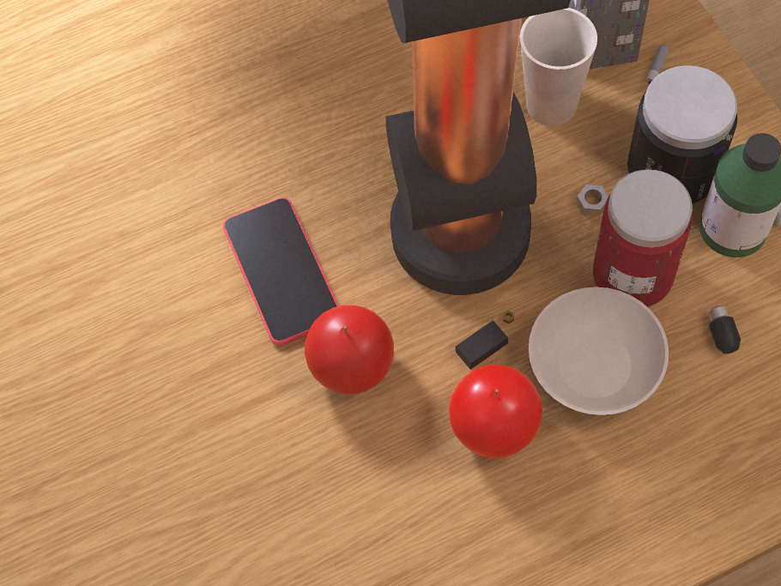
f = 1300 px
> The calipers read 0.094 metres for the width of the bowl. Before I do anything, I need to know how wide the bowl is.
I'll go with the given 0.094 metres.
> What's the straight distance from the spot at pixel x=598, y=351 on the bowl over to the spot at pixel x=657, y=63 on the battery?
I get 0.247 metres.
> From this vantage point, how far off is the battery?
The depth is 1 metre.
